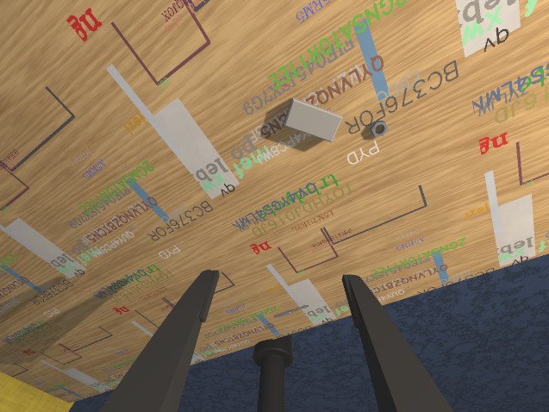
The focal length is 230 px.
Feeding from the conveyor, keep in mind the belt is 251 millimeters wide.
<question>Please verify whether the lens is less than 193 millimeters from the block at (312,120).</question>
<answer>No.</answer>
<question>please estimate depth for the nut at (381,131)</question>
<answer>272 millimeters.</answer>
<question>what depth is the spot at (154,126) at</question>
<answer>282 millimeters.</answer>
